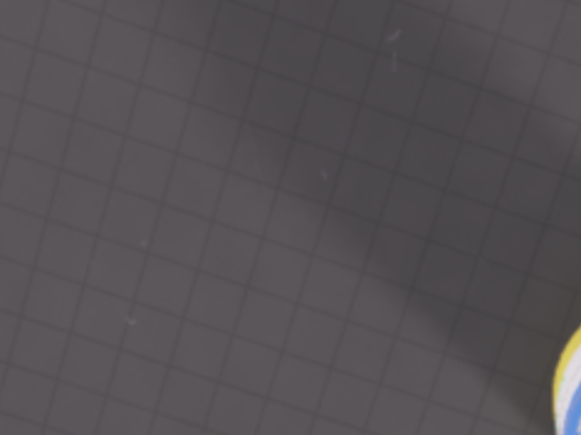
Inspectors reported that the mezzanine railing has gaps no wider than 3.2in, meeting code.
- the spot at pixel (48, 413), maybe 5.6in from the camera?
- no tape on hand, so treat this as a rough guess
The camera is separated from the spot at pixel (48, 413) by 11.3in.
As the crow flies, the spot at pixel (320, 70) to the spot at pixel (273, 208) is 1.4in.
